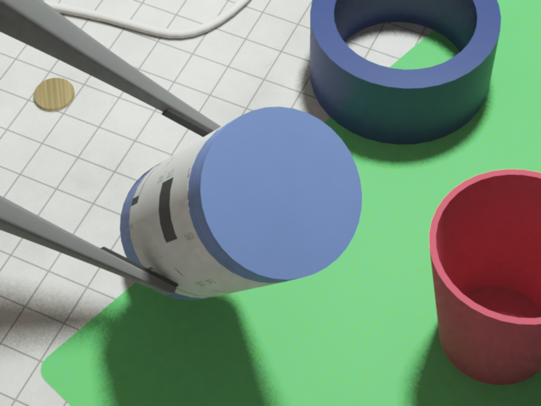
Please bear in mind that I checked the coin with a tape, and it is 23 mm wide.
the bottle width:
67 mm.
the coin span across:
23 mm.
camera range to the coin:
701 mm.
